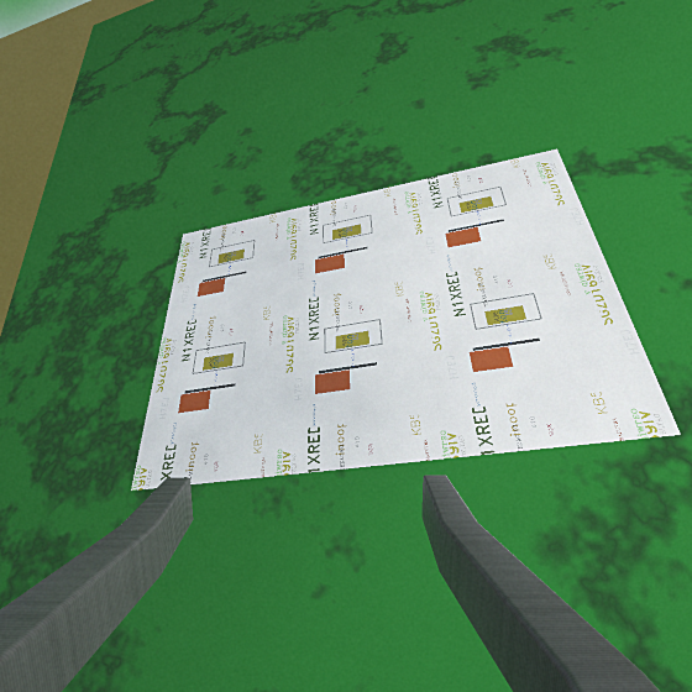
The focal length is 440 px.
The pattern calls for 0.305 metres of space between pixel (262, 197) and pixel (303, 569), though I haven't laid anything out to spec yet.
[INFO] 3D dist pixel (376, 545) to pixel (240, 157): 0.349 metres
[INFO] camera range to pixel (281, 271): 0.321 metres
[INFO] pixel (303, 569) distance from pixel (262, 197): 0.284 metres
